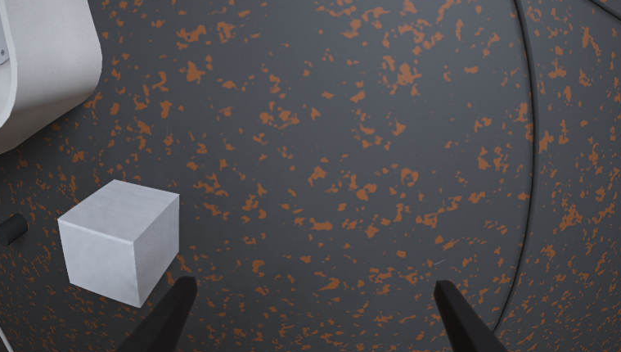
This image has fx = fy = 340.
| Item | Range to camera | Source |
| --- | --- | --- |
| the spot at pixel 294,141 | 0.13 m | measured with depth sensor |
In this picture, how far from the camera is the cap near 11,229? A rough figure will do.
about 0.14 m
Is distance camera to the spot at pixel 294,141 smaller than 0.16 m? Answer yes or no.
yes
